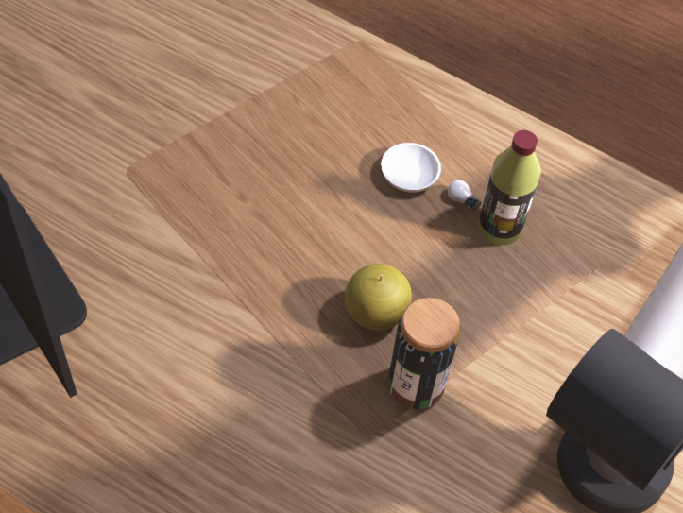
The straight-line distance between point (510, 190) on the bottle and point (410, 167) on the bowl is 0.2 meters.
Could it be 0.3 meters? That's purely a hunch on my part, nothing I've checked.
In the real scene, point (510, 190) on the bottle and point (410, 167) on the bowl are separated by 0.2 meters, point to point.
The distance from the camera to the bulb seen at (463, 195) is 1.5 meters.
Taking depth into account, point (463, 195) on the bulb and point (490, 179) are 0.1 meters apart.
